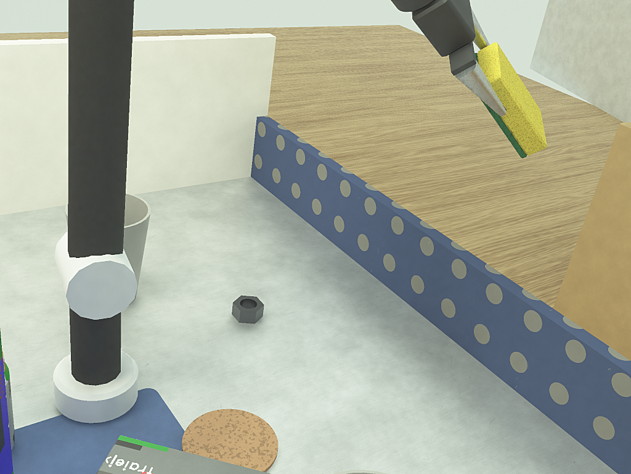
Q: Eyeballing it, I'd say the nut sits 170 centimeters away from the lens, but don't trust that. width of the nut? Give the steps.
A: Distance from the camera ≈ 84.0 cm
Edge pixels: (232, 308), (263, 310)
Span in the image = √((263 - 232)² + (310 - 308)²) = 31 px
Focal length ≈ 720 px
Real span = distance from the camera × span in the image / focal length = 84.0 × 31 / 720 = 3.6 cm
